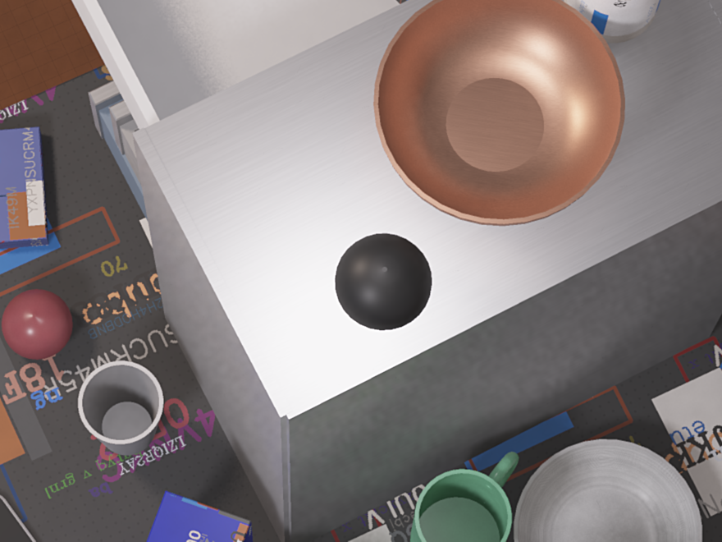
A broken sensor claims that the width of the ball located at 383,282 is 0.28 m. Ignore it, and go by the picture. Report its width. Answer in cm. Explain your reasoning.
Distance: about 197.8 cm
Edge pixels: (335, 282), (431, 282)
Apparent size = 431 - 335 = 96 px
Focal length: about 3090 px
Physical size = distance * apparent size / focal length = 197.8 * 96 / 3090 = 6.1 cm
